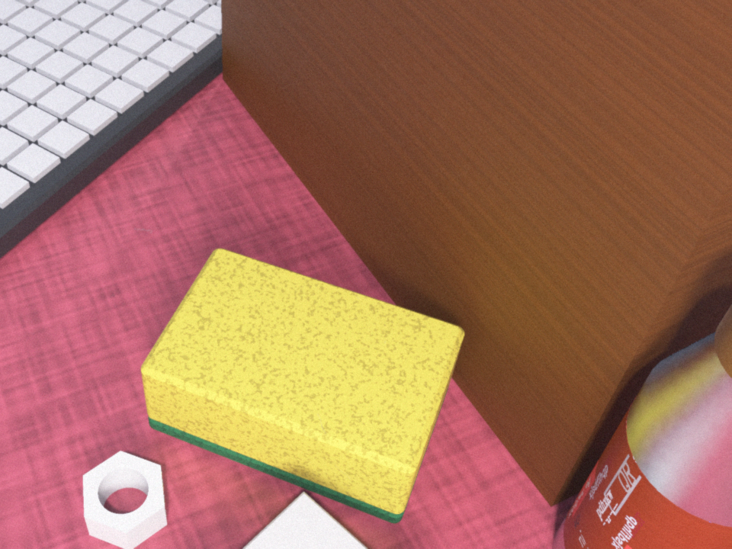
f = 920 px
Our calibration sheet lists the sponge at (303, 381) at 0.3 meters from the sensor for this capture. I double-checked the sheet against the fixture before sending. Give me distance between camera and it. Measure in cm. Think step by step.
Depth = 30.0 cm (as stated)
Answer: 30.0 cm
